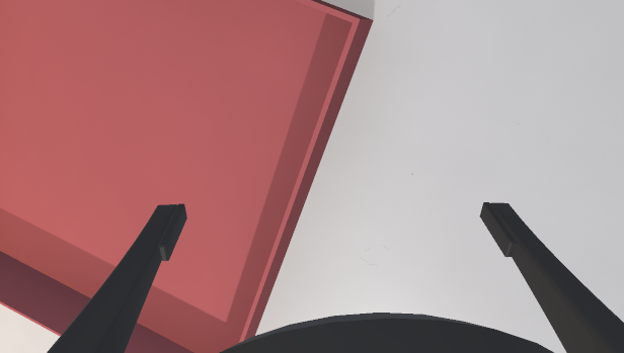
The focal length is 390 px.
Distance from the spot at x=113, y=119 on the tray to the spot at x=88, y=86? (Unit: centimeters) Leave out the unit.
2.3
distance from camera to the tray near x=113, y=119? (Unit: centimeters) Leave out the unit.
22.8
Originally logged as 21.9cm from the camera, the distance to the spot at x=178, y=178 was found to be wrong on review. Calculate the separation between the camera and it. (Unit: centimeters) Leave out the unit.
23
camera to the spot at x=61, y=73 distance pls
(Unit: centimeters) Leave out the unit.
22.7
